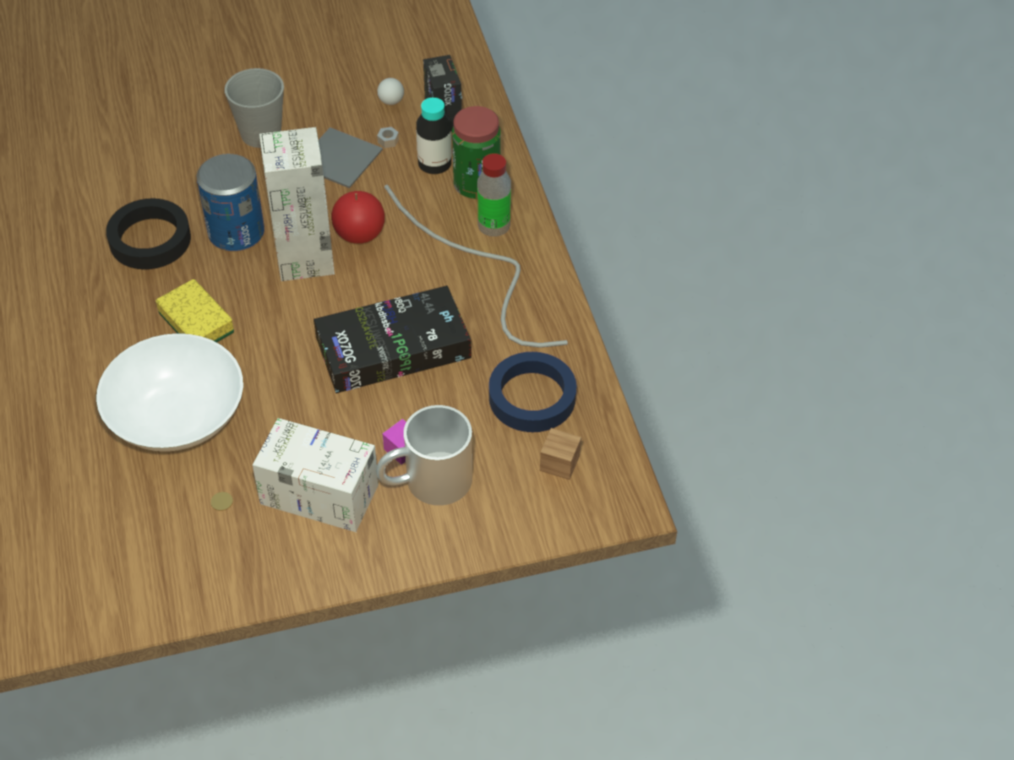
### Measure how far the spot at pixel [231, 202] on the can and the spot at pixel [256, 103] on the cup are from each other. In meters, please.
0.26 metres

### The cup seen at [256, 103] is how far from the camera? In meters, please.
2.22 metres

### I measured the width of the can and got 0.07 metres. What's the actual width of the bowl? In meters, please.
0.16 metres

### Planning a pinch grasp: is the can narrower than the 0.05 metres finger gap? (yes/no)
No

